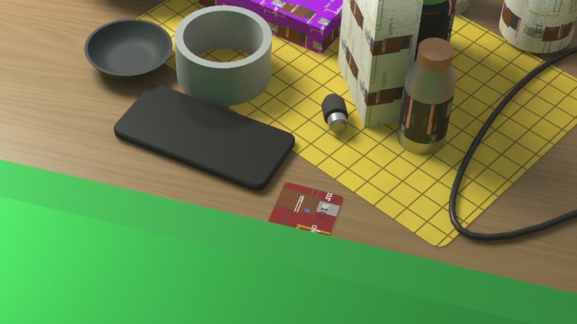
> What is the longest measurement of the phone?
6.1 inches
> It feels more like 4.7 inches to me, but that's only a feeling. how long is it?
6.1 inches
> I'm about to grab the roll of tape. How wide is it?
3.5 inches
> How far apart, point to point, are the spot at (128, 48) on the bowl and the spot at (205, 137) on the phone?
5.9 inches
